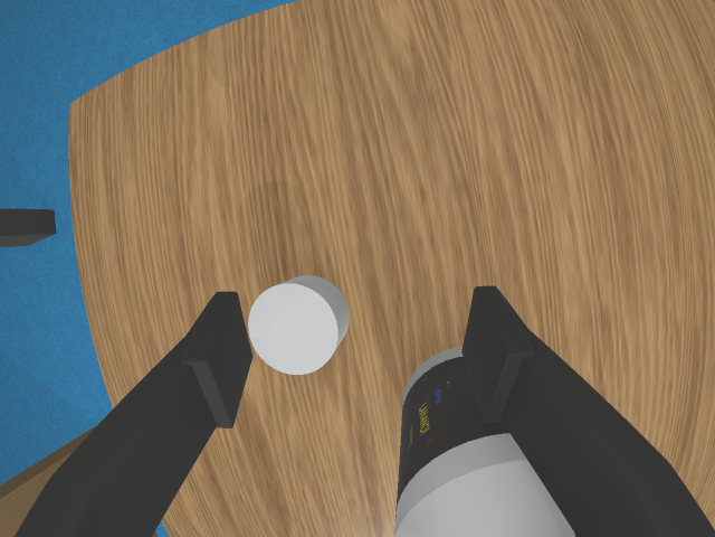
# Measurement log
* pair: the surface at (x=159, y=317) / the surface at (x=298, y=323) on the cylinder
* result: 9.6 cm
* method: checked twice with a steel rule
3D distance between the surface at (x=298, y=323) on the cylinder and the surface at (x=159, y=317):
9.6 cm
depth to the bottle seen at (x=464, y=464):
7.6 cm
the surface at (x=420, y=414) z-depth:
11.8 cm
